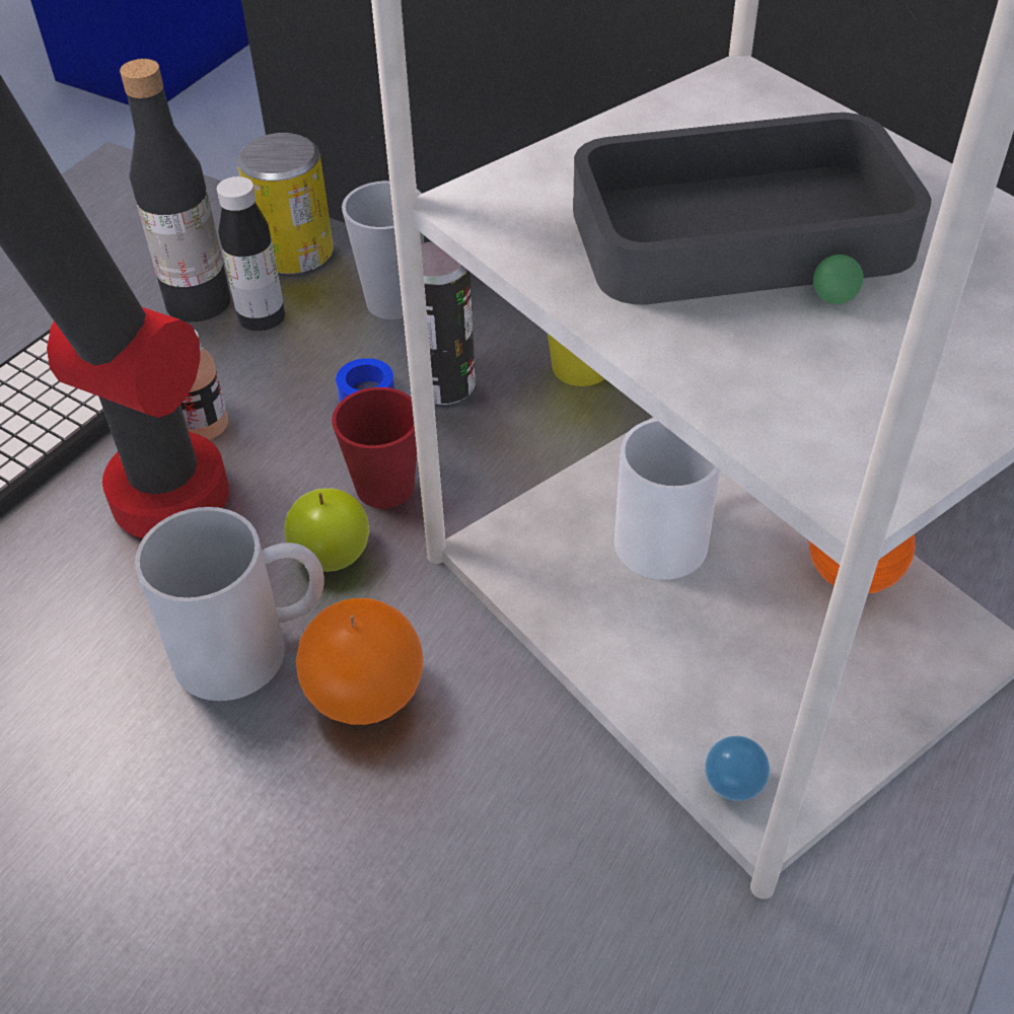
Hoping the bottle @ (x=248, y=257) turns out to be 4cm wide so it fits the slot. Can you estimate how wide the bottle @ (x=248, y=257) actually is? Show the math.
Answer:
Depth ≈ 107.6 cm
Edges: (224, 258), (273, 248)
Apparent size = √((273 - 224)² + (258 - 248)²) = 50 px
Focal length ≈ 1260 px
Physical size = depth · apparent size / focal length = 107.6 · 50 / 1260 = 4.3 cm
